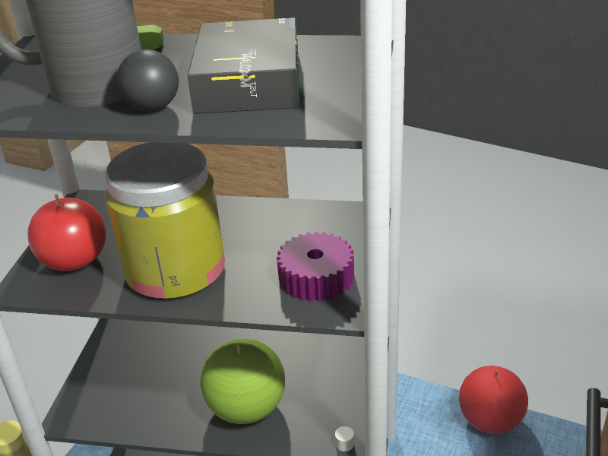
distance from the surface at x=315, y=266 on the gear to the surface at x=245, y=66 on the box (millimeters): 165
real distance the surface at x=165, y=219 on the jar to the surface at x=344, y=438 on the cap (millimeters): 251
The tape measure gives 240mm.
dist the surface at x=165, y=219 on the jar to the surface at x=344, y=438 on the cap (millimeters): 240
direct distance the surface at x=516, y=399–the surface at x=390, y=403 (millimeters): 130
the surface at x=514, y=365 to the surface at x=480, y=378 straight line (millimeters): 1313
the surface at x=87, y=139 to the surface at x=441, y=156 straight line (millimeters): 2583
